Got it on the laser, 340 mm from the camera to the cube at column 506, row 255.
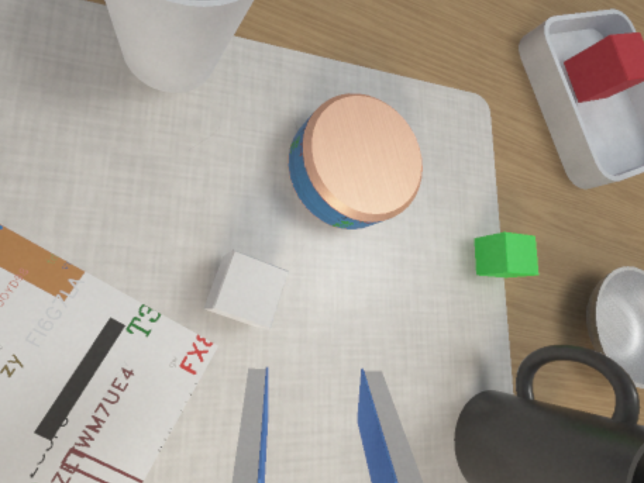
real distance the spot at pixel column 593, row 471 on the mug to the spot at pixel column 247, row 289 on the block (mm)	217
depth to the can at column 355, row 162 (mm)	286
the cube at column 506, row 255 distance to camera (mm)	340
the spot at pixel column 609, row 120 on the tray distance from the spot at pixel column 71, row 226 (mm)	544
